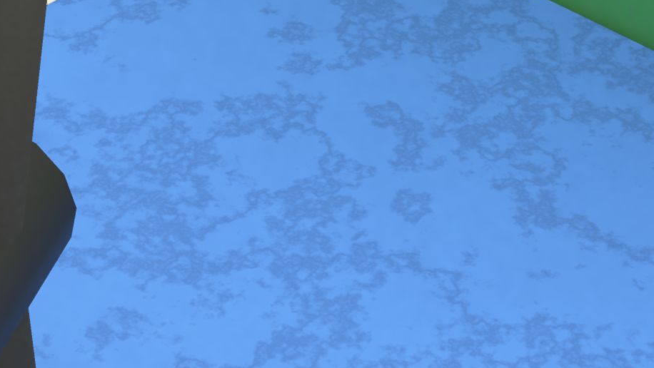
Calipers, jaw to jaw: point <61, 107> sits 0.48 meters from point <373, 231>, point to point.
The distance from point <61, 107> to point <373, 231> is 0.48 meters.
